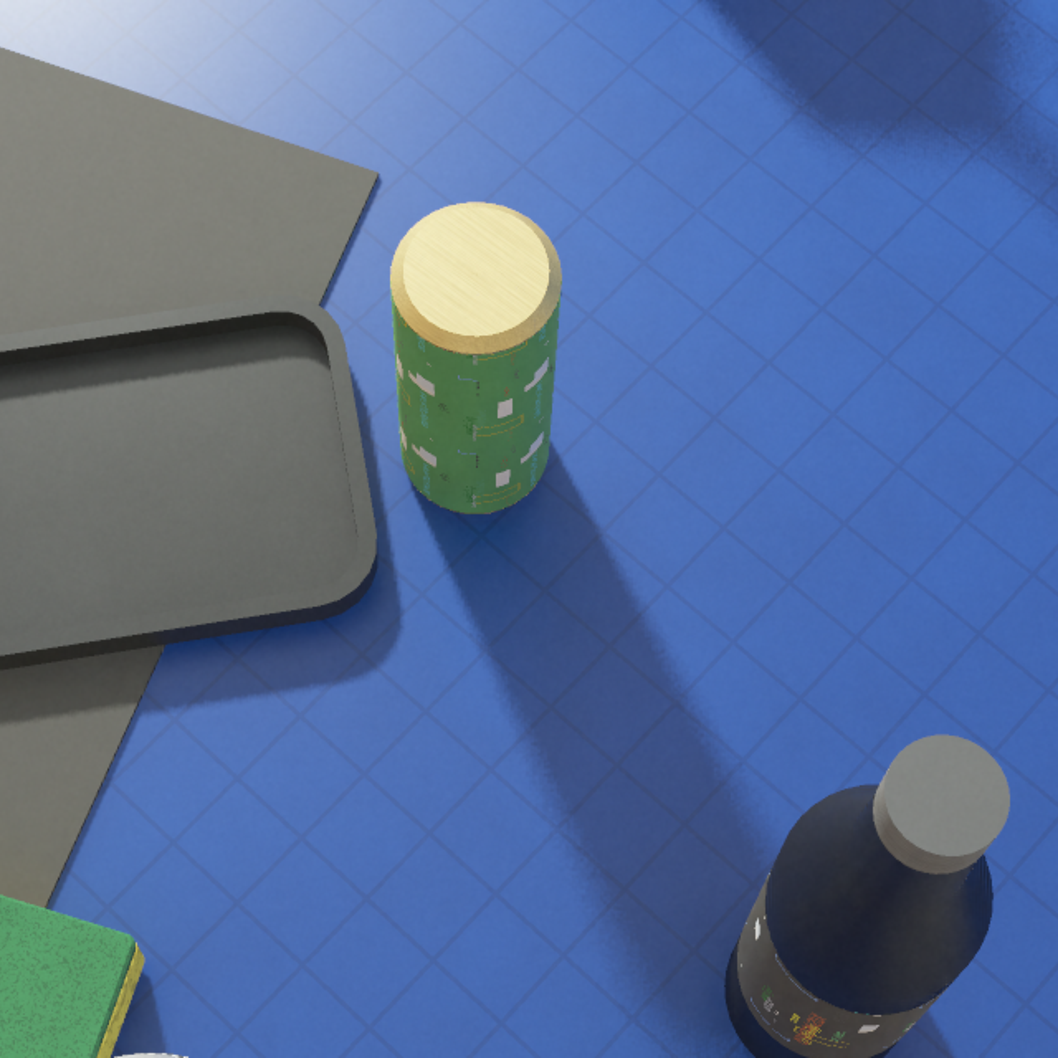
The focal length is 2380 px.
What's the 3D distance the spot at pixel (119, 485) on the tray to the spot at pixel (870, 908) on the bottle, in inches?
13.5 inches
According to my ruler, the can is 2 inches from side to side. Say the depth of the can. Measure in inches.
28.9 inches
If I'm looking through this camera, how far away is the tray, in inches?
33.6 inches
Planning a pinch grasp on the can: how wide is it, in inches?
2 inches
